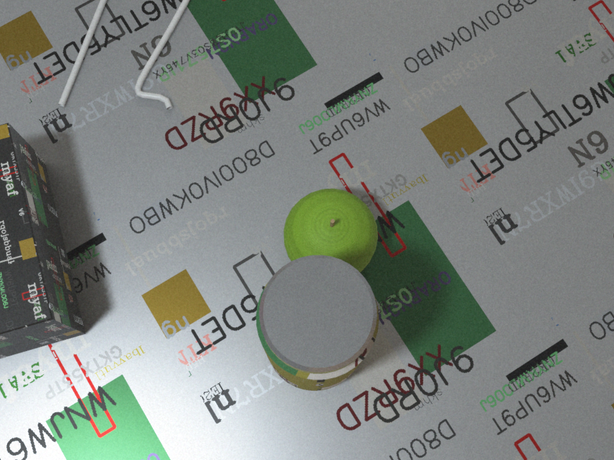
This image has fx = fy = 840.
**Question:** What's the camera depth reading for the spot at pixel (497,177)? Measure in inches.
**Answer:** approx. 22.5in

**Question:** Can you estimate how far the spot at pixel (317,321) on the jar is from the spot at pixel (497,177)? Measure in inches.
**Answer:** approx. 8.7in

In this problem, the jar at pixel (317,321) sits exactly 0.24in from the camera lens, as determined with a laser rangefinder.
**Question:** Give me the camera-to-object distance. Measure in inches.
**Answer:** 0.24in can't be right. It looks like about 16in.

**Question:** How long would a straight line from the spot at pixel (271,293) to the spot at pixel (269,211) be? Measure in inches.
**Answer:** approx. 6.4in

